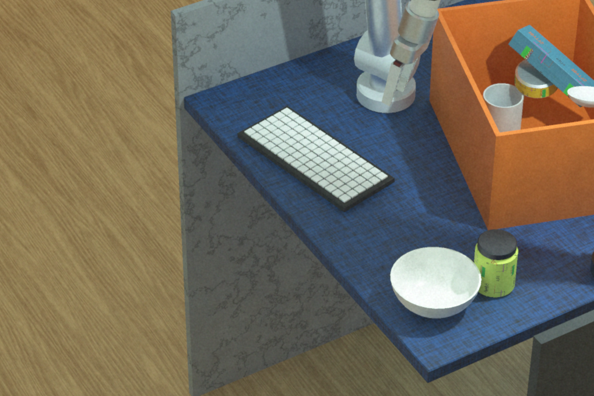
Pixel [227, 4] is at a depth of 3.79 m.
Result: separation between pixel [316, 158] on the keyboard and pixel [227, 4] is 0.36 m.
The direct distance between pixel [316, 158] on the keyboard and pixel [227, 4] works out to 0.36 m.
